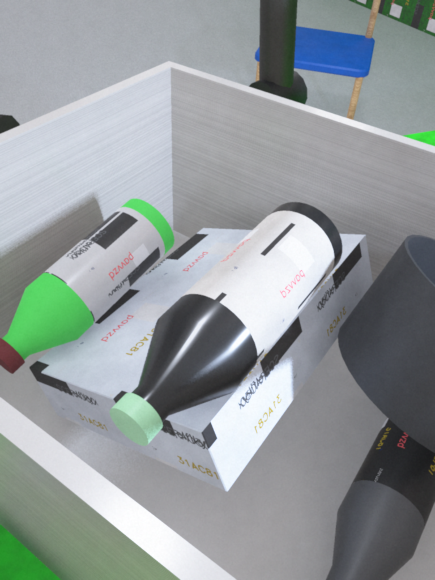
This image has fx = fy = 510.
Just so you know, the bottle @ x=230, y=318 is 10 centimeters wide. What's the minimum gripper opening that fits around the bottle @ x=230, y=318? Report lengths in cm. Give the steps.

Actual size ≈ 10.0 cm (your figure)
So the width is 10.0 cm.
